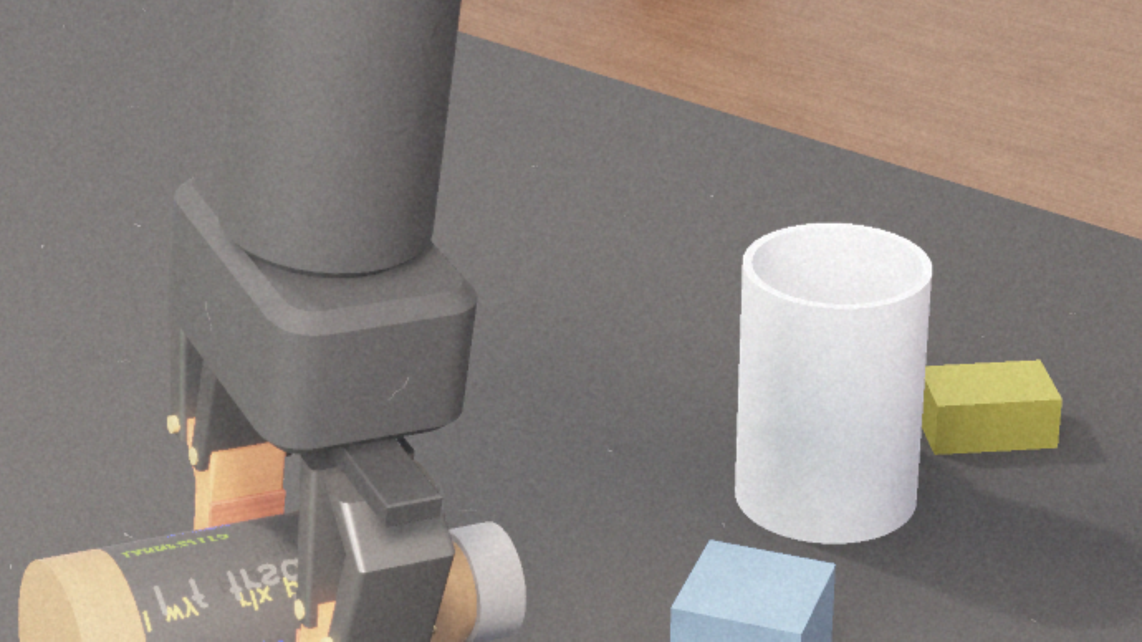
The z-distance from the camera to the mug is 96.5 centimetres.
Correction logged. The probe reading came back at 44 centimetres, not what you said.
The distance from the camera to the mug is 44 centimetres.
